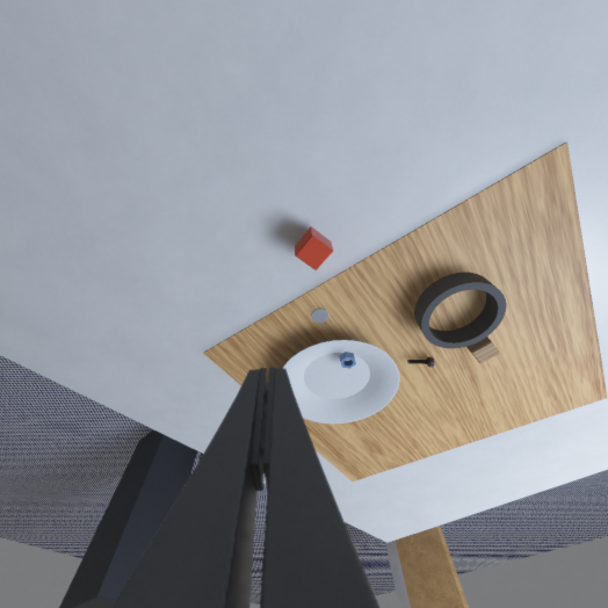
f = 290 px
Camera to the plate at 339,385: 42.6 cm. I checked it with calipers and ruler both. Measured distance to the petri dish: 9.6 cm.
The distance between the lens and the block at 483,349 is 36.2 cm.
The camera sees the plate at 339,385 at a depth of 42.6 cm.
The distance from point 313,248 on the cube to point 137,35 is 21.4 cm.
